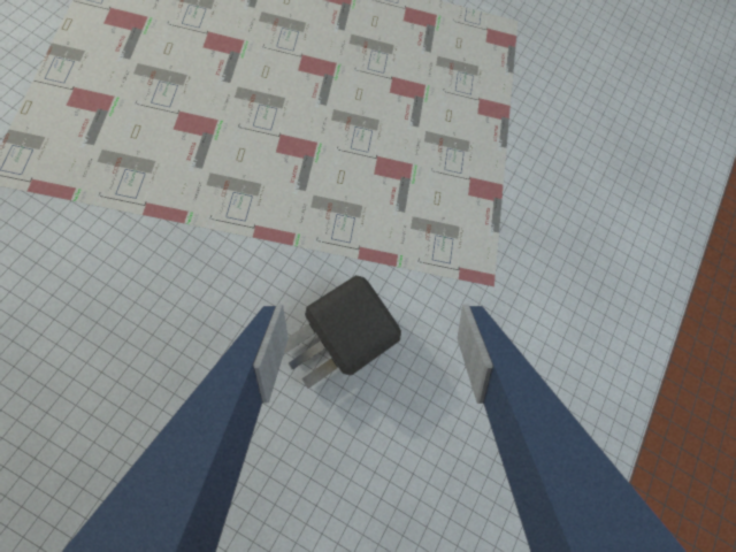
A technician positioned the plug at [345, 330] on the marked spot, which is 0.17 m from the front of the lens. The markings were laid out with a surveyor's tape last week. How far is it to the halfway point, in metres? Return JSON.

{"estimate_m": 0.085}

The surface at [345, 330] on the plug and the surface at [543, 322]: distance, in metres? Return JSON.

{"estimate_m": 0.13}

